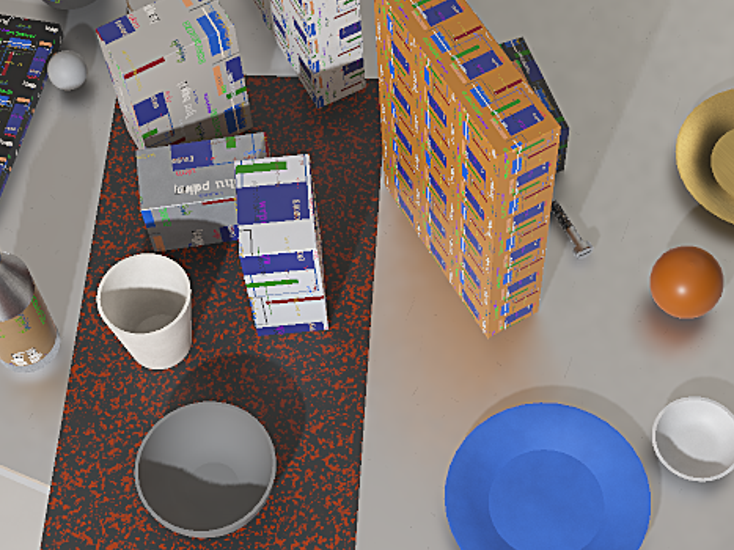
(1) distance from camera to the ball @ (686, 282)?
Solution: 4.5 feet
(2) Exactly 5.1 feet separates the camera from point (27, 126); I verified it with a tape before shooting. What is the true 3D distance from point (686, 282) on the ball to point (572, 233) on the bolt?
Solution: 0.4 feet
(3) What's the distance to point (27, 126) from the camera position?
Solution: 5.1 feet
